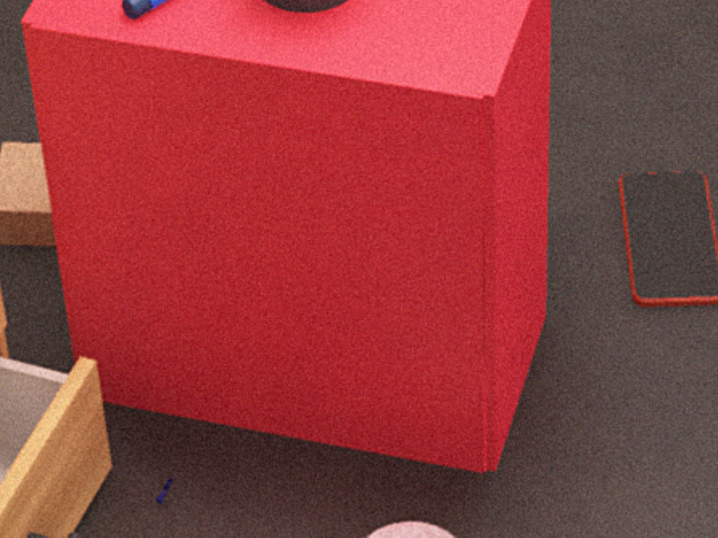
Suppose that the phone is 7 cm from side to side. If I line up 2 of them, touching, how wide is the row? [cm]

14 cm.

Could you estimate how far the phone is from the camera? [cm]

Approximately 207 cm.

